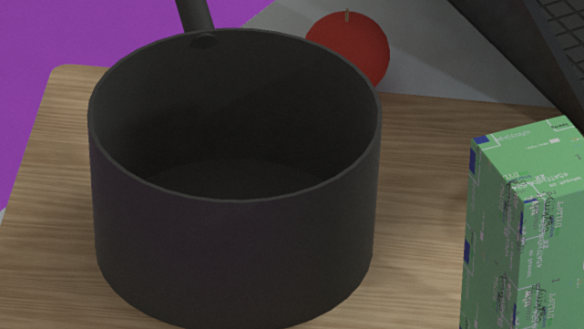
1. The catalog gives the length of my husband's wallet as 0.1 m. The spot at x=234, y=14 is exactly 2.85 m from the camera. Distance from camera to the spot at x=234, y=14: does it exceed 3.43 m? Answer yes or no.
no
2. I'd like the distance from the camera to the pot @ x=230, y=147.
1.81 m
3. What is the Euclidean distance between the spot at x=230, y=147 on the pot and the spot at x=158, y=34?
1.02 m
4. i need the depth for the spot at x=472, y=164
1.59 m
